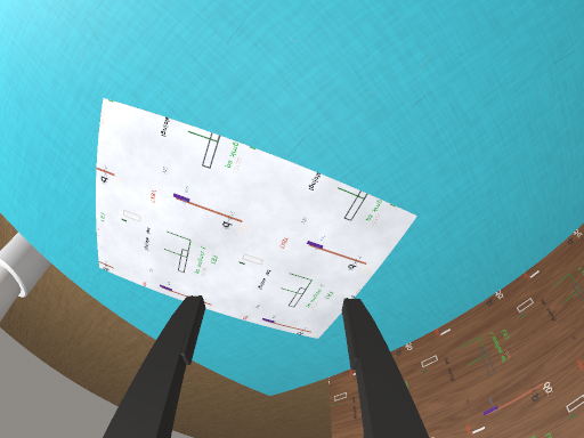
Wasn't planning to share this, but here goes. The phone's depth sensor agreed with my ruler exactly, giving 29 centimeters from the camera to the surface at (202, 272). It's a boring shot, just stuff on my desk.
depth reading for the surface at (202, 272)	29 centimeters
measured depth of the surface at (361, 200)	24 centimeters
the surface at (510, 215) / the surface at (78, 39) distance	45 centimeters
